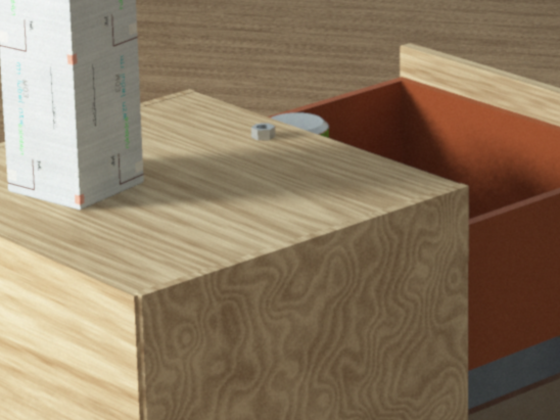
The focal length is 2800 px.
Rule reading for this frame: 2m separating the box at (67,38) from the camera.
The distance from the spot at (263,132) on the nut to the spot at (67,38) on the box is 0.23m.
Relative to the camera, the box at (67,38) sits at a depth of 2m.
